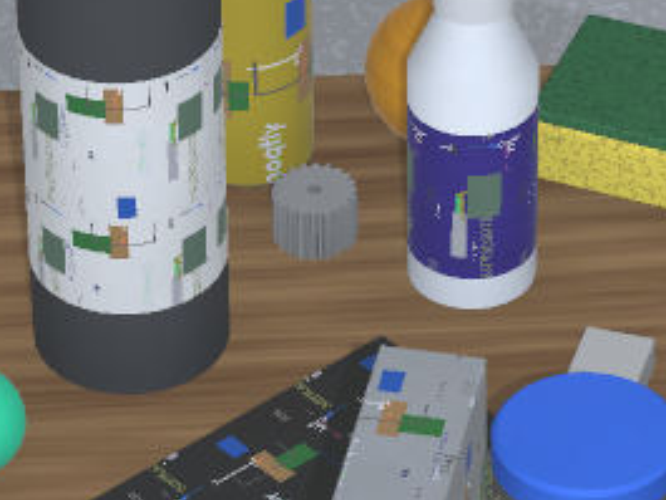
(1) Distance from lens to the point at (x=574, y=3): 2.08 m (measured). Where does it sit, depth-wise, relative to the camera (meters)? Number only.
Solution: 2.08
